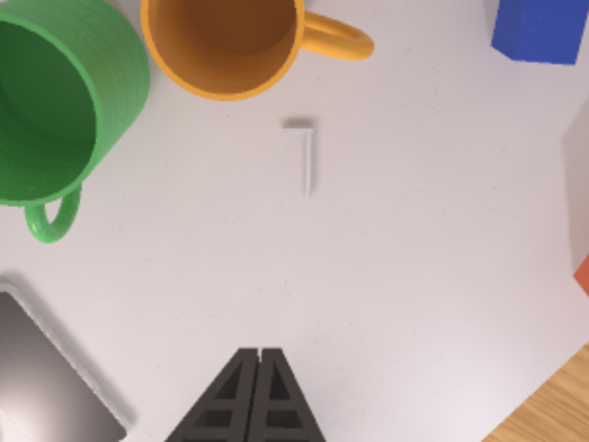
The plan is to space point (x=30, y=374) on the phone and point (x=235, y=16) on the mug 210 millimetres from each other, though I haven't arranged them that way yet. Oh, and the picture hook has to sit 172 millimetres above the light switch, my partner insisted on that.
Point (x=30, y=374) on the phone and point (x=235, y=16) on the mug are 289 millimetres apart.
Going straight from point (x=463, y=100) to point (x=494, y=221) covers 84 millimetres.
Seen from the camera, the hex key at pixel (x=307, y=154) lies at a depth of 391 millimetres.
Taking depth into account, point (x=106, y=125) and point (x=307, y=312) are 207 millimetres apart.
